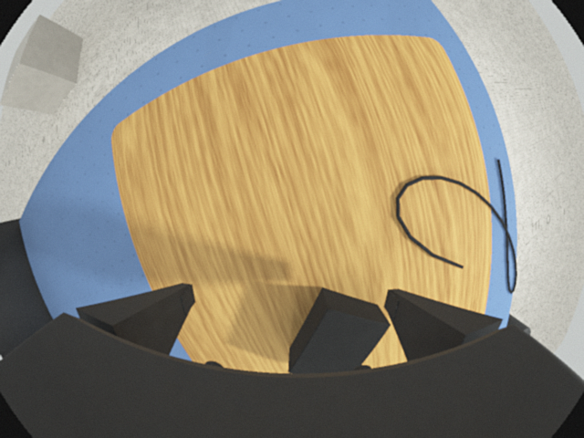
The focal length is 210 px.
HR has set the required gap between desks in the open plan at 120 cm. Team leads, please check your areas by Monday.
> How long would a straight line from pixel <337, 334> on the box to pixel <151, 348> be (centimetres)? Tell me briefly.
Roughly 10.4 cm in a straight line.
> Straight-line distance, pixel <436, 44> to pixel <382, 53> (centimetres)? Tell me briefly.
I'd say 6.7 cm.
